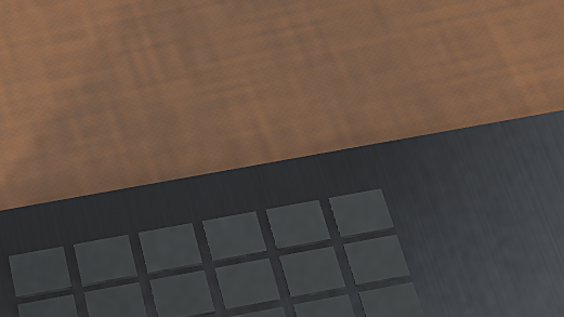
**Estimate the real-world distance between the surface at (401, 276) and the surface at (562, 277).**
around 46 millimetres

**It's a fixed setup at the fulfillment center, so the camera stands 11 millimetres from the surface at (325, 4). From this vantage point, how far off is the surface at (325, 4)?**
11 millimetres can't be right. It looks like about 801 millimetres.

